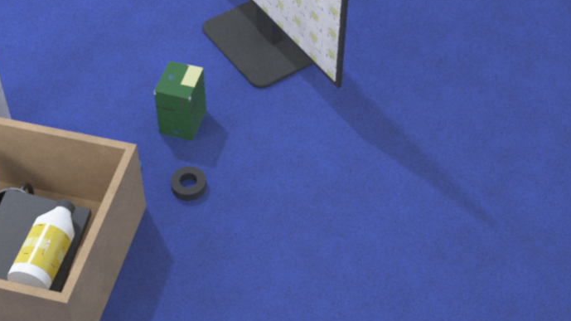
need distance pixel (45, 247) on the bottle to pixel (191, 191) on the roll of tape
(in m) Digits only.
0.33
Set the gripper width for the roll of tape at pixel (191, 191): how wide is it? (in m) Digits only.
0.06
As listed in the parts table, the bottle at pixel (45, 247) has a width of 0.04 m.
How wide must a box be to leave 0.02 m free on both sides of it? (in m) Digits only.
0.08
